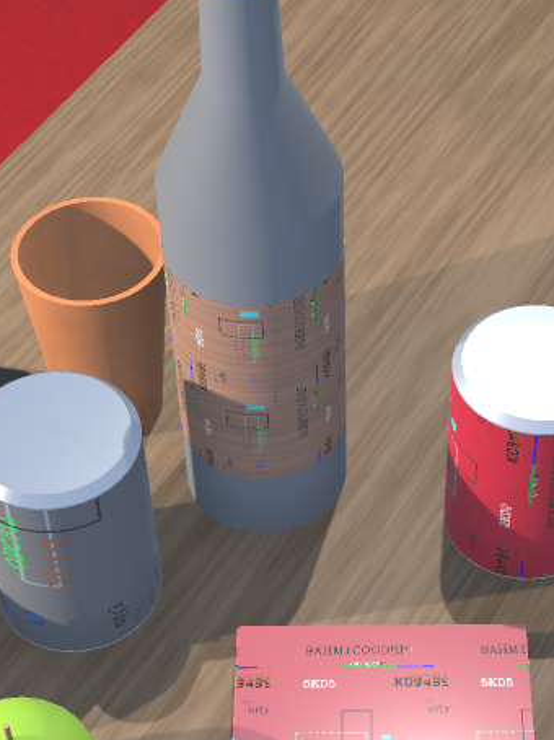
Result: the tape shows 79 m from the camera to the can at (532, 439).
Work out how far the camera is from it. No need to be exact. It looks closer to 79 centimetres, so I'd double-check that 79 m.
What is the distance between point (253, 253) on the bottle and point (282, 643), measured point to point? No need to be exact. 18 centimetres
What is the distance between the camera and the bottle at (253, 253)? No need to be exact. 76 centimetres
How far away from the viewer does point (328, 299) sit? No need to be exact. 80 centimetres
